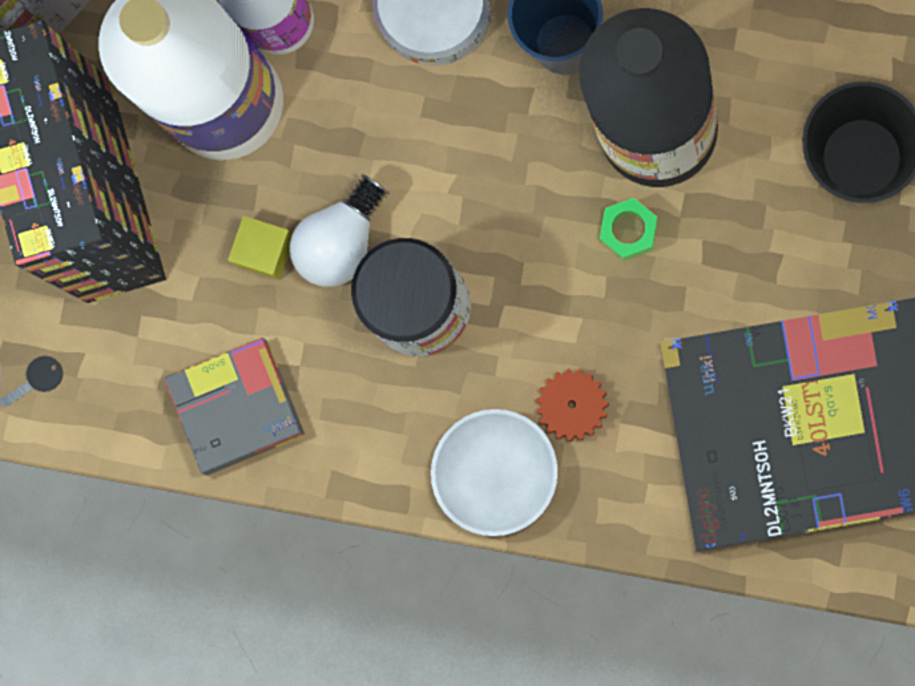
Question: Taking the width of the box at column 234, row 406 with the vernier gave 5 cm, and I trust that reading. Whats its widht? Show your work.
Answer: Physical size = 5.0 cm, as given
No estimate is needed, so the answer is 5.0 cm.
